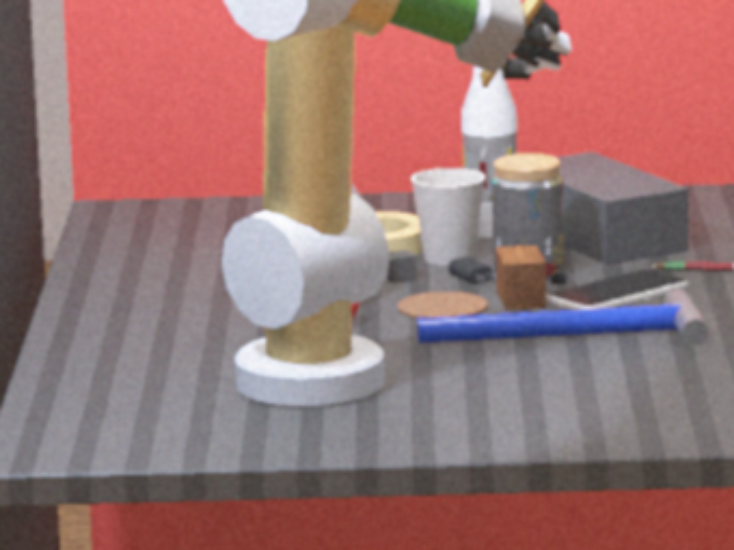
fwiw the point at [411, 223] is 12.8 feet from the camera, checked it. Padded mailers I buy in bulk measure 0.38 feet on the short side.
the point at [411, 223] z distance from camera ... 12.8 feet
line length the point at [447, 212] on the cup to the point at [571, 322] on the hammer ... 1 foot
